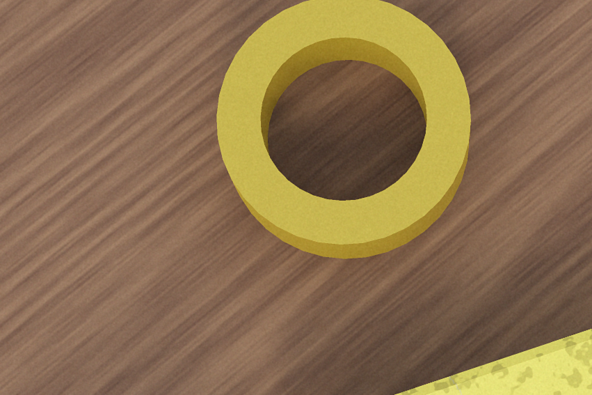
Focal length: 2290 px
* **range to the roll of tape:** 44.6 cm
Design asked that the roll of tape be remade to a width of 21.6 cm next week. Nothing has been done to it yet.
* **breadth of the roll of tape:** 4.8 cm
